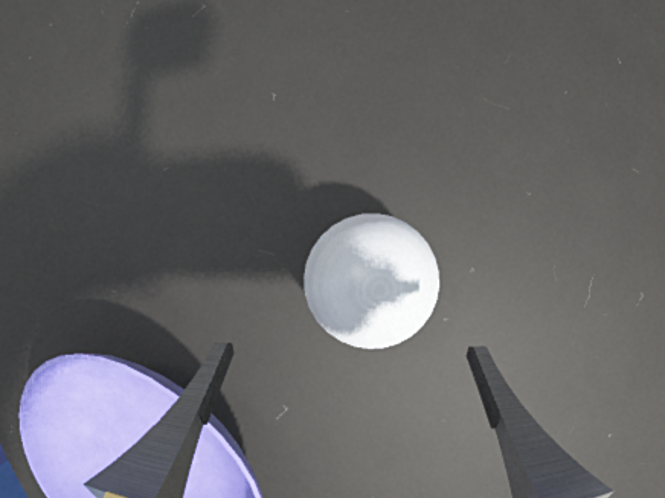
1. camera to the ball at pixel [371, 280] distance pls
145 mm
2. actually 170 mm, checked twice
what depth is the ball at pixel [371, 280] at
170 mm
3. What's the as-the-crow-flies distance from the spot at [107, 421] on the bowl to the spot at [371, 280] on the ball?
263 mm
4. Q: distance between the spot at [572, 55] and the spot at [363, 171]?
228 mm
